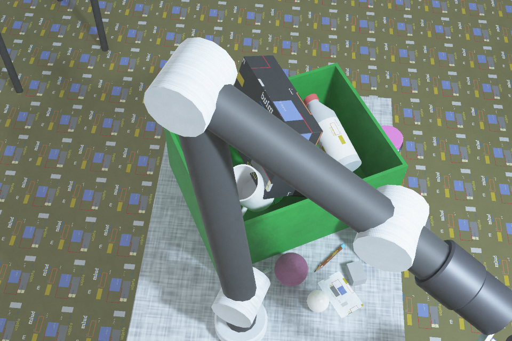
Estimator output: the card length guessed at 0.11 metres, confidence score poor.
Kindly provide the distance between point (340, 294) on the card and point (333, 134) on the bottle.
0.32 metres
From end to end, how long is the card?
0.08 metres
